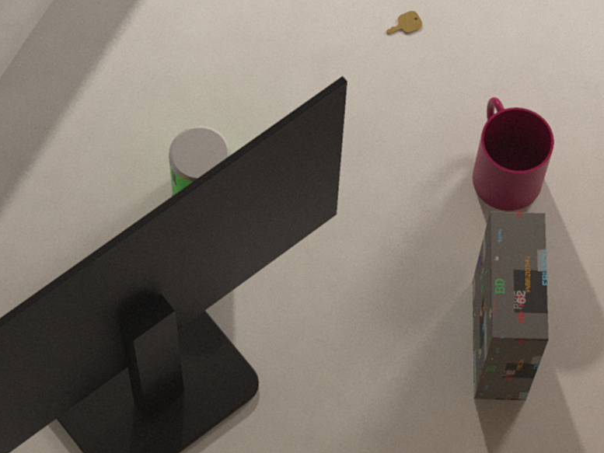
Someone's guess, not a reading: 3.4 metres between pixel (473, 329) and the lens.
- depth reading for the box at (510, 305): 2.3 metres
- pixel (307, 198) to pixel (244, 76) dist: 0.4 metres
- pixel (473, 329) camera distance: 2.5 metres
